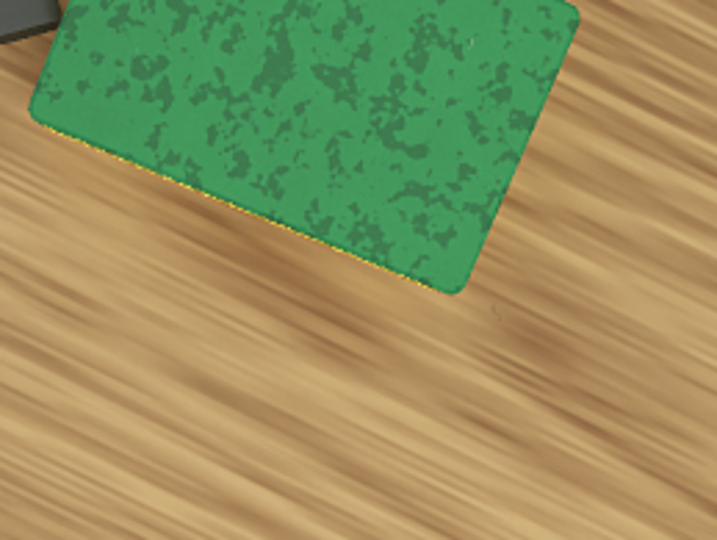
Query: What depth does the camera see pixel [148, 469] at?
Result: 354 millimetres, roughly.
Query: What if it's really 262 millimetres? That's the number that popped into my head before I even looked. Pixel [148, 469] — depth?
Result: Approximately 354 millimetres.
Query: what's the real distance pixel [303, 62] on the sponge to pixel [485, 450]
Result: About 97 millimetres.
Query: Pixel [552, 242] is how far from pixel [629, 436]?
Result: Looks like 47 millimetres.
